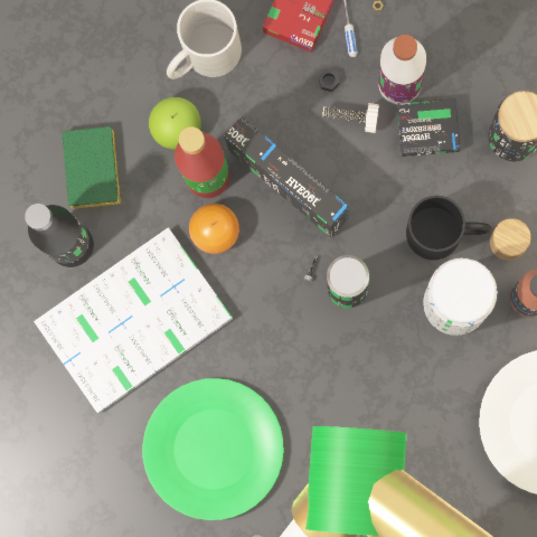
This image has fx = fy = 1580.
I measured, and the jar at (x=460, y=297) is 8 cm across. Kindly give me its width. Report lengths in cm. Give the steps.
Physical size = 8.0 cm (given)
So the width is 8.0 cm.
